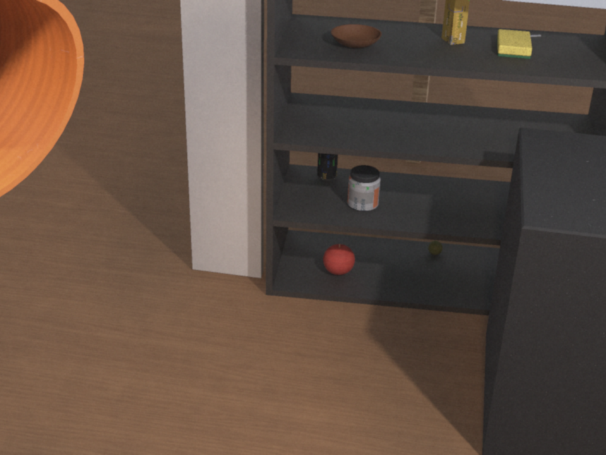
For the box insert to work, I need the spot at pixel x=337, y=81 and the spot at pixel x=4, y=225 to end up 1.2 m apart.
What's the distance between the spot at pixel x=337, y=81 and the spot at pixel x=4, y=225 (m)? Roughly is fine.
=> 1.5 m
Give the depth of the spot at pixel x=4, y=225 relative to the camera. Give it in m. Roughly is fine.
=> 2.7 m
